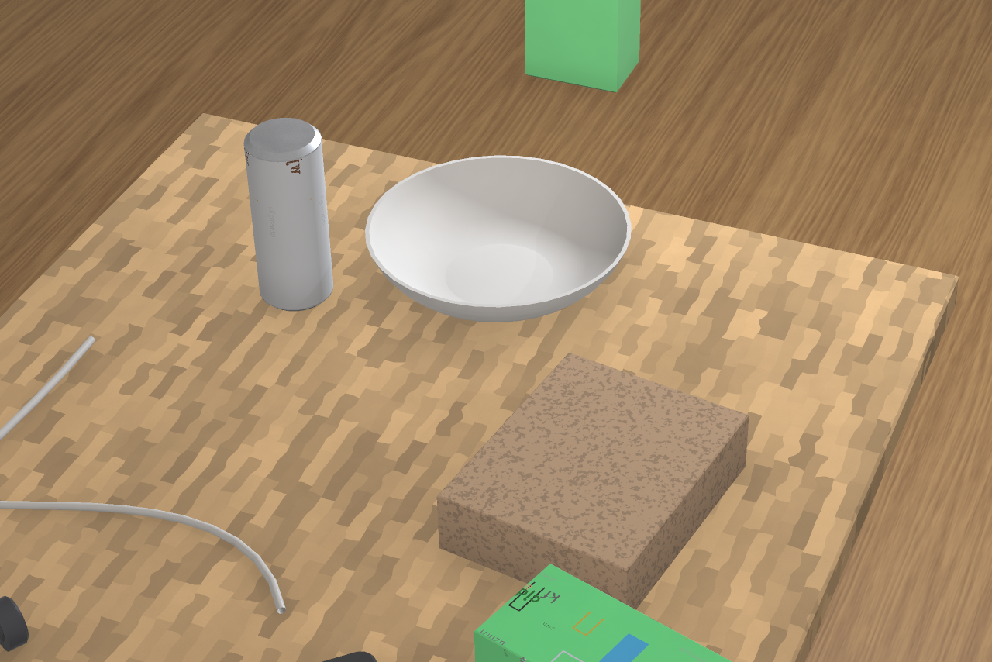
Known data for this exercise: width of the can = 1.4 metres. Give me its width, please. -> Roughly 0.05 metres. The 1.4 metres figure must have the wrong number or unit.
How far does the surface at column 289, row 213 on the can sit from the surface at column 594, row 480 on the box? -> The distance is about 0.31 metres.
